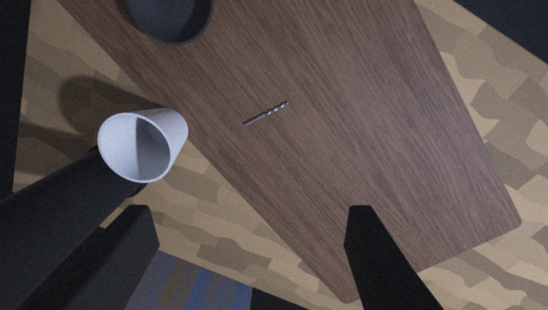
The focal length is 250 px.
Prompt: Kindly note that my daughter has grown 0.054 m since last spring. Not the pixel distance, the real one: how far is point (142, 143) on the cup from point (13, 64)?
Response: 1.3 m

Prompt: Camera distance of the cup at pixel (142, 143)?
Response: 0.334 m

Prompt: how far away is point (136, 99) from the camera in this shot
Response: 0.336 m

